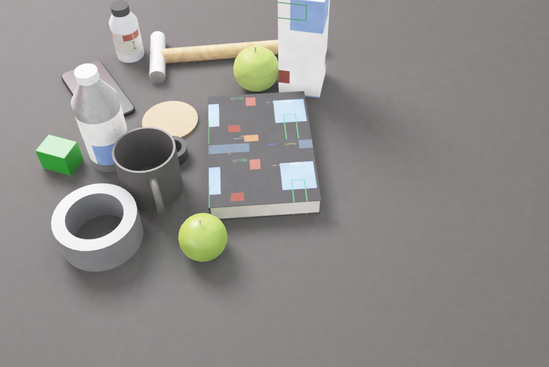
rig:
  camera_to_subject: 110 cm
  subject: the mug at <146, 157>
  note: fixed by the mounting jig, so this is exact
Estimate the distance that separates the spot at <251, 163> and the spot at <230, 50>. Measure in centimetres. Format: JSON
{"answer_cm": 33.6}
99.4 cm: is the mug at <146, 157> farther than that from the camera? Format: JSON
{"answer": true}
